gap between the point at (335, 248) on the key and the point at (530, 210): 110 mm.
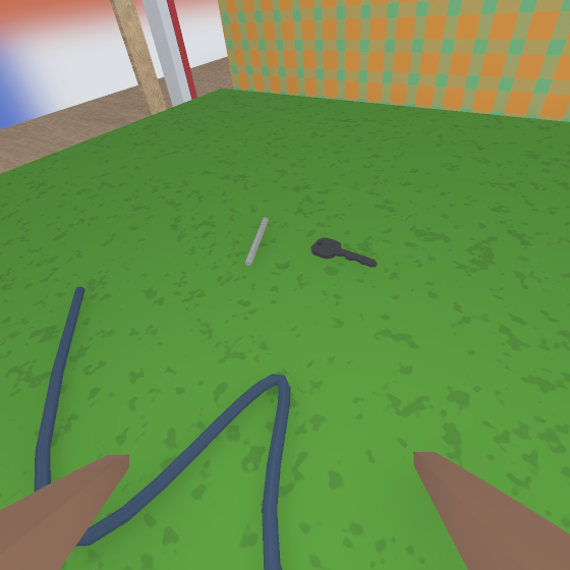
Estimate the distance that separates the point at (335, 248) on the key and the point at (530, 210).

110 mm

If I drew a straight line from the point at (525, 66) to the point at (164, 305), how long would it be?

342 mm

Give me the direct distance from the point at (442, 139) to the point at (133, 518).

296 mm

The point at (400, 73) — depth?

352 mm

